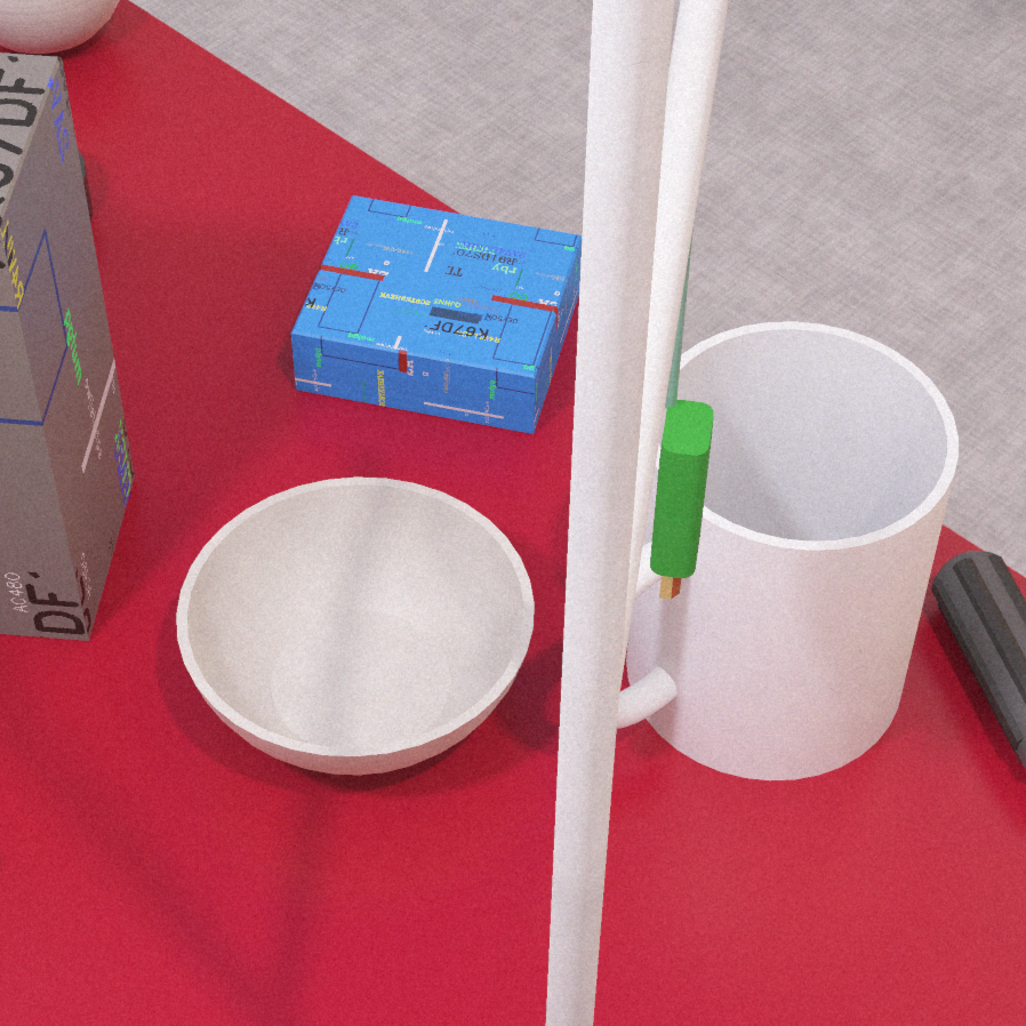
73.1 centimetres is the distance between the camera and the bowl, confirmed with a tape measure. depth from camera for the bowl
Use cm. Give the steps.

Depth ≈ 73.1 cm (from the question)
There's nothing to calculate: the depth is 73.1 cm.
